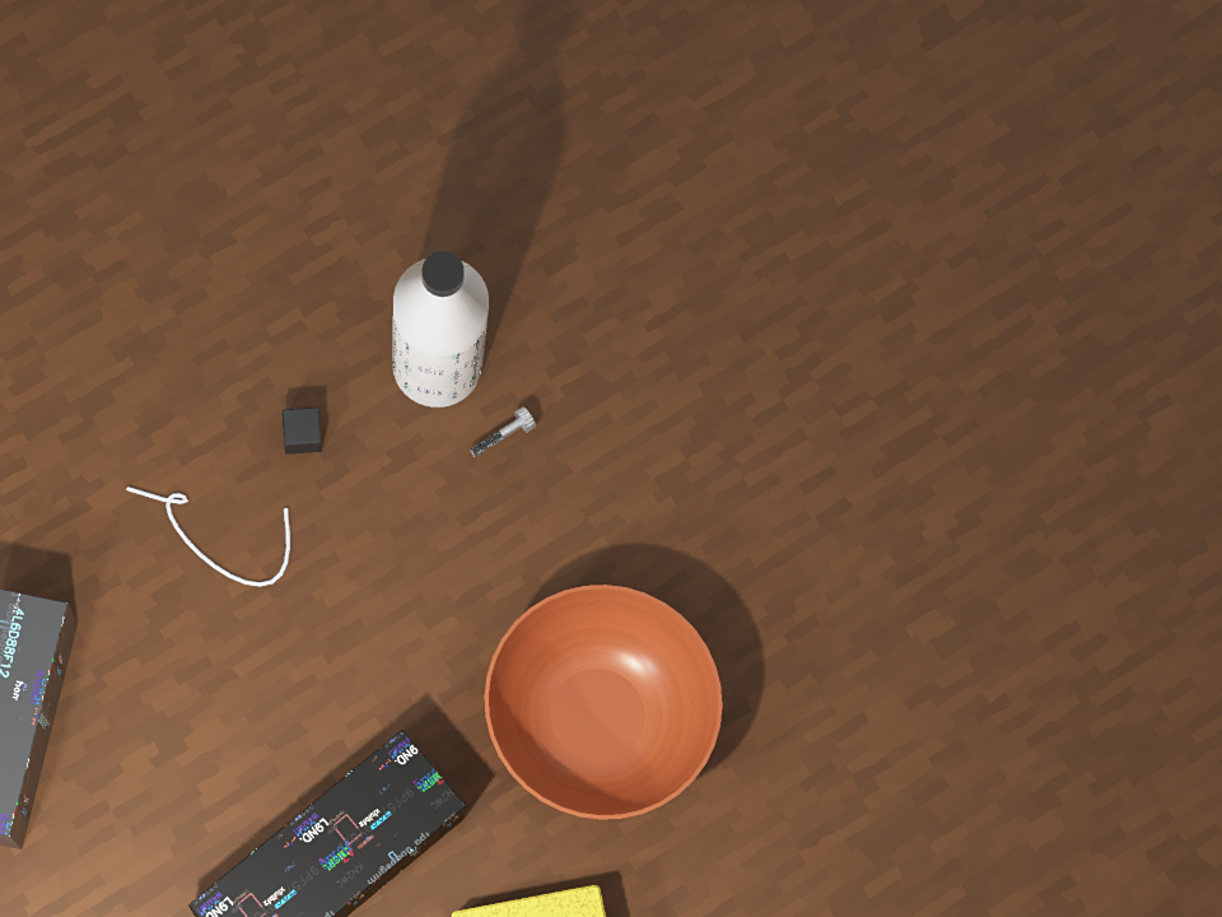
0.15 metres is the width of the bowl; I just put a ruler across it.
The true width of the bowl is 0.15 metres.
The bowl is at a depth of 1.82 metres.
